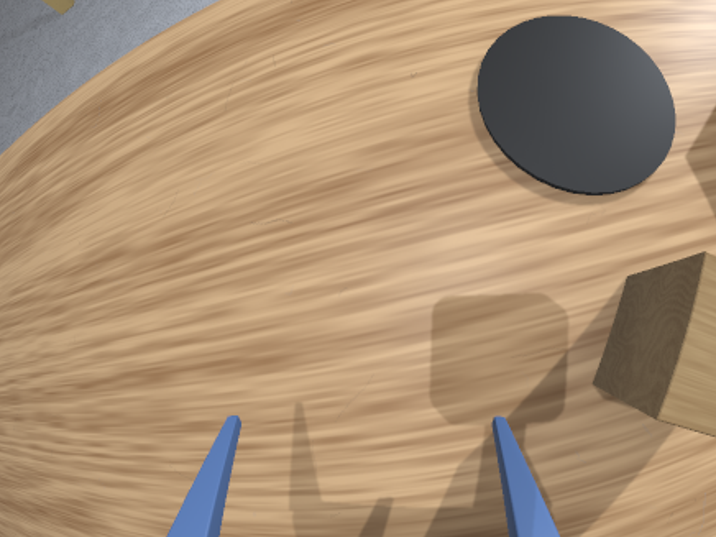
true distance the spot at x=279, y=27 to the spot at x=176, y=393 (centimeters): 20.8
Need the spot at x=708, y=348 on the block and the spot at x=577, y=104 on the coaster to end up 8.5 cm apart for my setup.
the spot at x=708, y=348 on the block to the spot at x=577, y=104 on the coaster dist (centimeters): 11.9
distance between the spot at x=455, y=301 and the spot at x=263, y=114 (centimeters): 13.3
